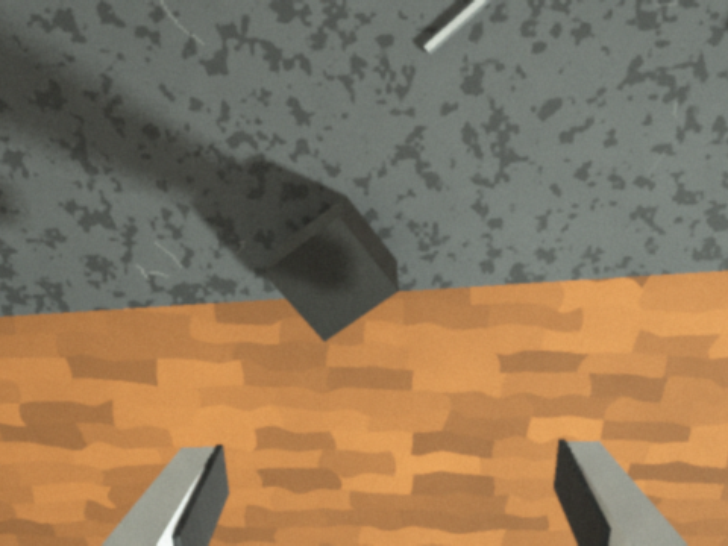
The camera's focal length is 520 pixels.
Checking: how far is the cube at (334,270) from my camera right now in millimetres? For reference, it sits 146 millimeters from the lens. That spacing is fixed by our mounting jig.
146 mm
